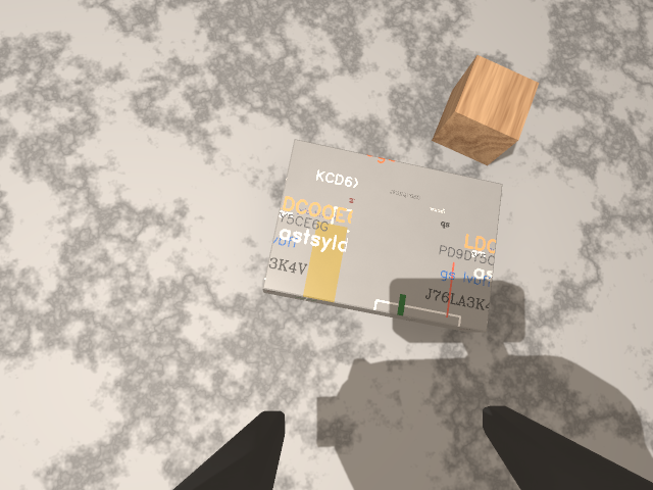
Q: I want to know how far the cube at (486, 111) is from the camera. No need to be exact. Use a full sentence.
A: The cube at (486, 111) is at a depth of 0.3 m.
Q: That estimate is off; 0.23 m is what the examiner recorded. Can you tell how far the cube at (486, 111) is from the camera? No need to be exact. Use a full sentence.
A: The cube at (486, 111) has a depth from the camera of 0.23 m.
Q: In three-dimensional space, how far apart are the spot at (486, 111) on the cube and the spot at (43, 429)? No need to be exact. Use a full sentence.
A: The Euclidean distance from the spot at (486, 111) on the cube to the spot at (43, 429) measures 0.26 m.
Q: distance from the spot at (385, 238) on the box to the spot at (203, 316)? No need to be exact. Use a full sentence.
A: Measured point to point, the spot at (385, 238) on the box and the spot at (203, 316) are 0.1 m apart.
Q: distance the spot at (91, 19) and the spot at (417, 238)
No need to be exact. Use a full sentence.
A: The Euclidean distance from the spot at (91, 19) to the spot at (417, 238) measures 0.22 m.
